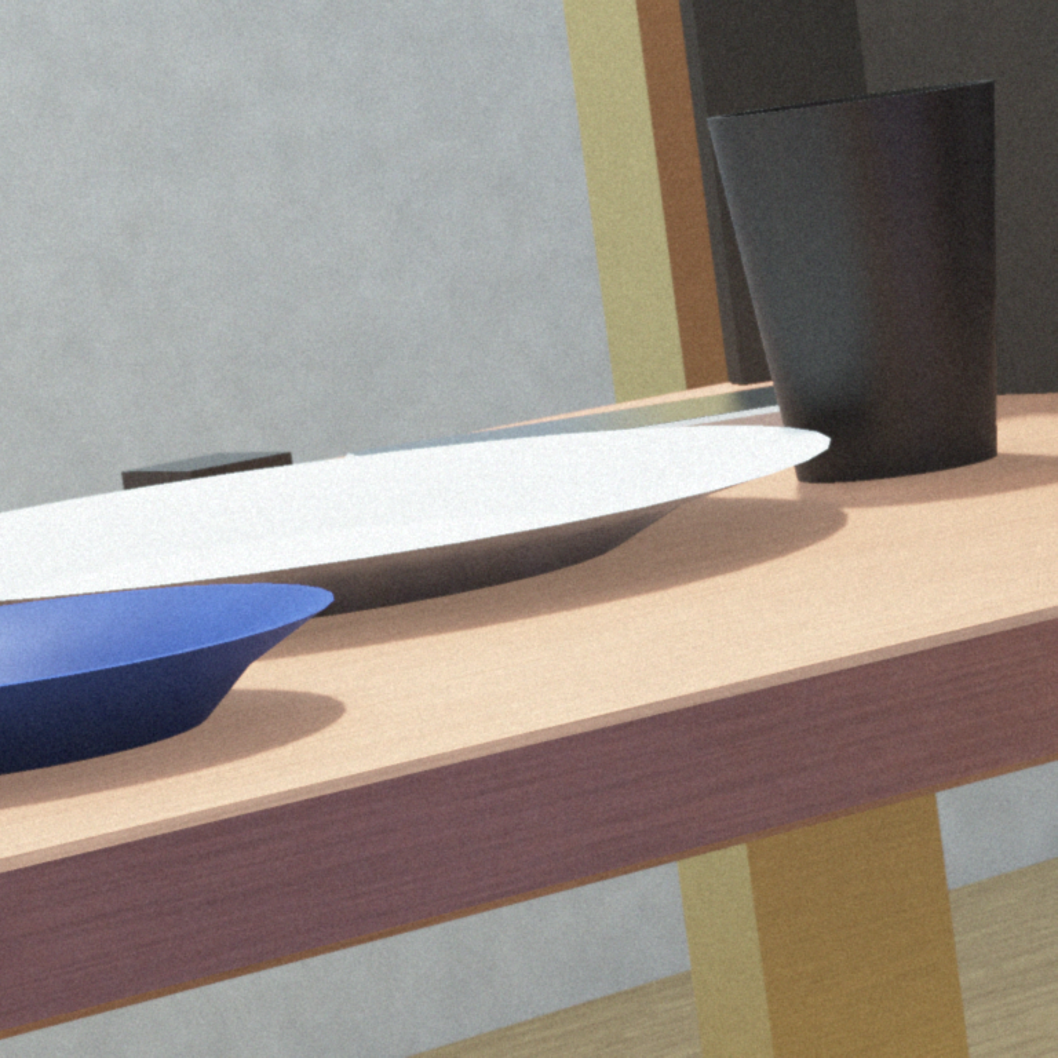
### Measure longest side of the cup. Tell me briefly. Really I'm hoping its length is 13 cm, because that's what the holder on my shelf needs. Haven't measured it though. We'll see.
It's 9.8 cm long.

